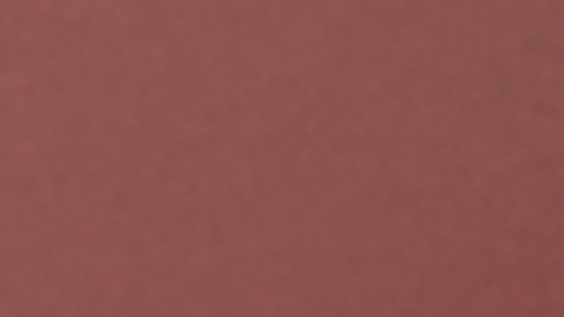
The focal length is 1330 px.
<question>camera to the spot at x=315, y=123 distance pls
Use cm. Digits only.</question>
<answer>13.6</answer>
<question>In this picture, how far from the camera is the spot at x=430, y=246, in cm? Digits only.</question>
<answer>15.6</answer>
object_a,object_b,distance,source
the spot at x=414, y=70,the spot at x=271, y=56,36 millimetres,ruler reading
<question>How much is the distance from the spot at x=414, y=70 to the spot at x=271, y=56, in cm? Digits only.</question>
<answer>3.6</answer>
